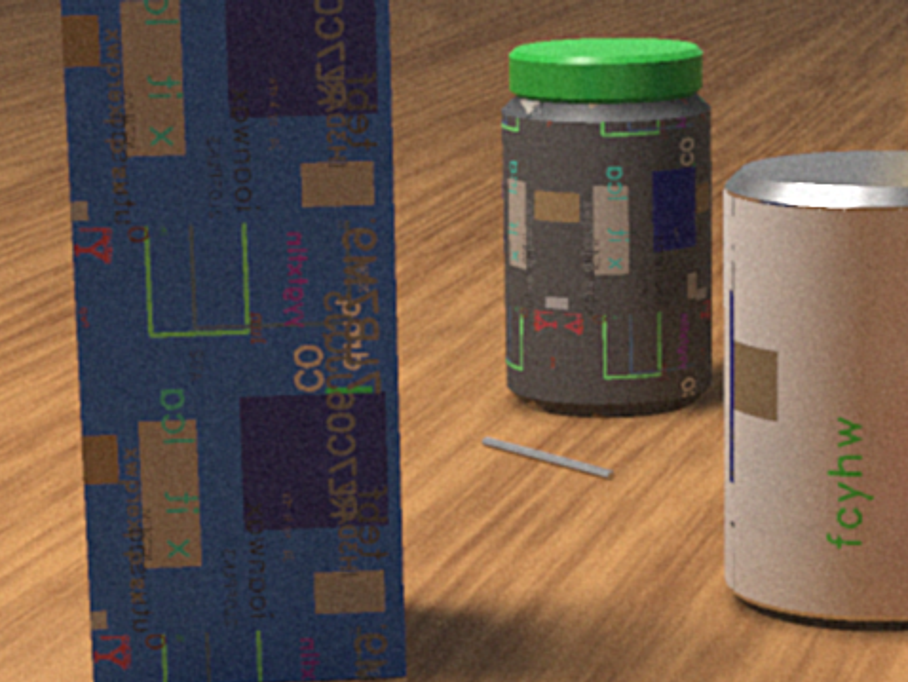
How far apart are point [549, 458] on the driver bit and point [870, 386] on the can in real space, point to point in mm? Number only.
214
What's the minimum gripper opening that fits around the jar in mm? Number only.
67
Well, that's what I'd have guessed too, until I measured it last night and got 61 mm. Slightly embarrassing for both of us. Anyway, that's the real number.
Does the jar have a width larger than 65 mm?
Nope
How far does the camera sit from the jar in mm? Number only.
926
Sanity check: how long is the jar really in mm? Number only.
112
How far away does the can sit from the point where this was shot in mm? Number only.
703
